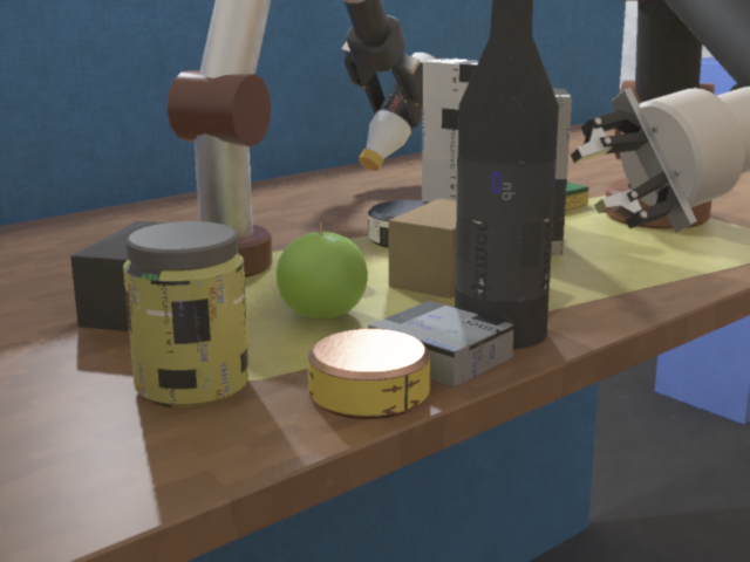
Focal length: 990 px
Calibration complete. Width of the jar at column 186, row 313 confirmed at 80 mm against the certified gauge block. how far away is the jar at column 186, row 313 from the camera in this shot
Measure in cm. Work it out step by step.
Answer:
Actual size ≈ 8.0 cm (from the question)
Edge pixels: (127, 319), (245, 309)
Size in pixels = sqrt((245 - 127)^2 + (319 - 309)^2) = 118 px
Depth = focal length * actual size / size in pixels = 990 * 8.0 / 118 = 67.1 cm
